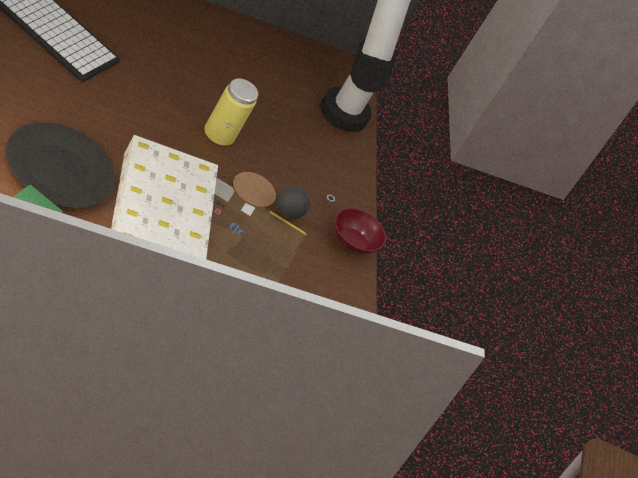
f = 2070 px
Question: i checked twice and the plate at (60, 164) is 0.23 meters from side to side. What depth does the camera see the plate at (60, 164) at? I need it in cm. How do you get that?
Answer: Actual size = 23.0 cm (from the question)
Edge pixels: (11, 135), (110, 193)
Size in pixels = √((110 − 11)² + (193 − 135)²) = 115 px
Depth = focal length × actual size / size in pixels = 2070 × 23.0 / 115 = 414.0 cm
